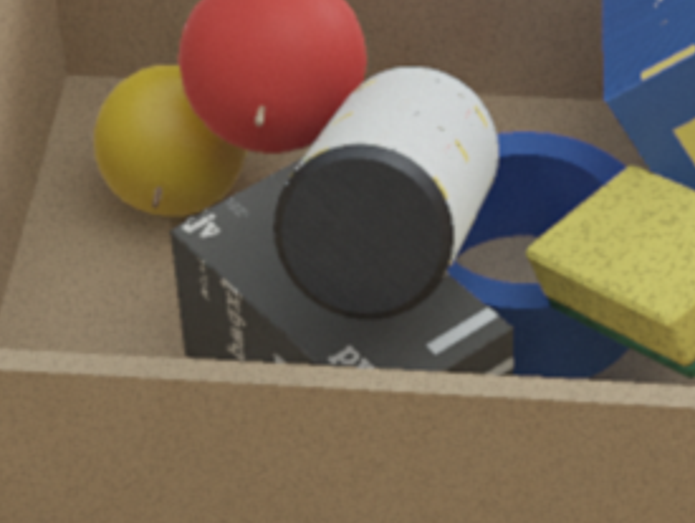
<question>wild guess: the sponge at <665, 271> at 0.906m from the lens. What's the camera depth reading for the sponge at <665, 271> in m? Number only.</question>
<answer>1.024</answer>
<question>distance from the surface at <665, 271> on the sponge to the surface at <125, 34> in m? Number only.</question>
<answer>0.332</answer>
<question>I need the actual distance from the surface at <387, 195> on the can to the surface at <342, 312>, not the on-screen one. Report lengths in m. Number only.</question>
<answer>0.048</answer>
